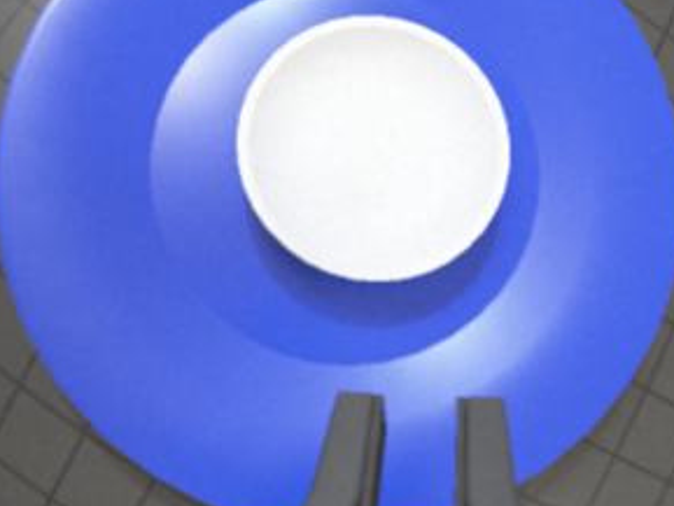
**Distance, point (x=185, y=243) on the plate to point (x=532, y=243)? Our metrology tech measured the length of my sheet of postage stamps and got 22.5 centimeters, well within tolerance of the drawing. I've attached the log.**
11.9 centimeters.

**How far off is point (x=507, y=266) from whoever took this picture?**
22.2 centimeters.

